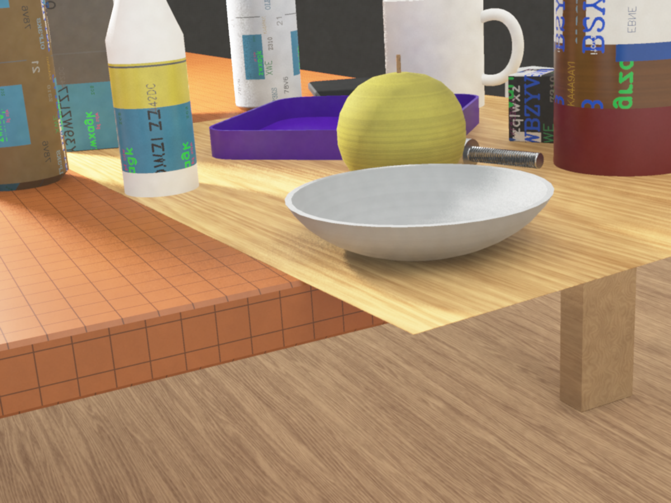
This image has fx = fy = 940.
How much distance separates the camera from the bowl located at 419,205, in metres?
The bowl located at 419,205 is at a depth of 0.485 m.
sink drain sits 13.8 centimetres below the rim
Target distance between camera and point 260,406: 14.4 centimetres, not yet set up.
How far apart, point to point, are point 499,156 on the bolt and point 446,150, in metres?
In the real scene, point 499,156 on the bolt and point 446,150 are separated by 0.073 m, point to point.
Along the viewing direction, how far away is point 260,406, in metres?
The camera sees point 260,406 at a depth of 2.29 m.
